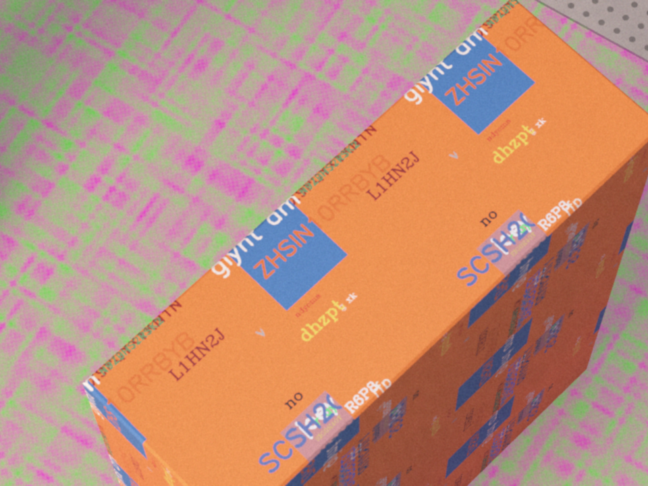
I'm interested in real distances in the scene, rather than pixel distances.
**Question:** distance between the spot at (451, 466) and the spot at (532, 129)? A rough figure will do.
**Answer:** I get 16 cm.

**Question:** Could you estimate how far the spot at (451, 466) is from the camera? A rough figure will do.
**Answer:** The spot at (451, 466) sits about 70 cm away.

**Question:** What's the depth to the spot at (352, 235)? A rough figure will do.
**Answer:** Its depth is about 57 cm.

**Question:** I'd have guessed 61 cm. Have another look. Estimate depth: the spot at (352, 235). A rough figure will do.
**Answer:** I'd say 57 cm.

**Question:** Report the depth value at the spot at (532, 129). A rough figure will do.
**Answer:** Looks like 58 cm.

